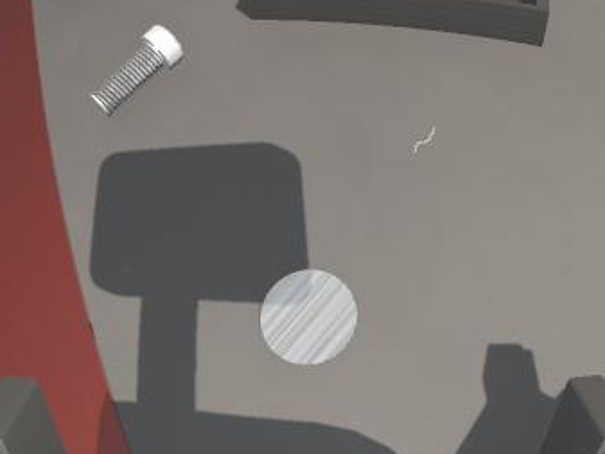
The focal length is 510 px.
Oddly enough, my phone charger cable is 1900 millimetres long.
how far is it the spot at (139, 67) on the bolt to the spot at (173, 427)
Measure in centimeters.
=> 12
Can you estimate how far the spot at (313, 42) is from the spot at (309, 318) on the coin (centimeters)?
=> 9.5
